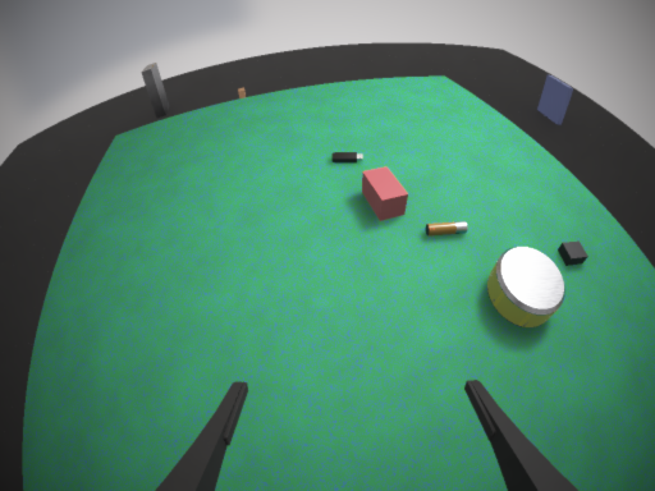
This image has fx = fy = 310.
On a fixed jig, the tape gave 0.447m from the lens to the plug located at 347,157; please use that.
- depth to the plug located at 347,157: 0.447m
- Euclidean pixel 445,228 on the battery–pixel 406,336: 0.141m
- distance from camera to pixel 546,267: 0.27m
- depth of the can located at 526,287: 0.258m
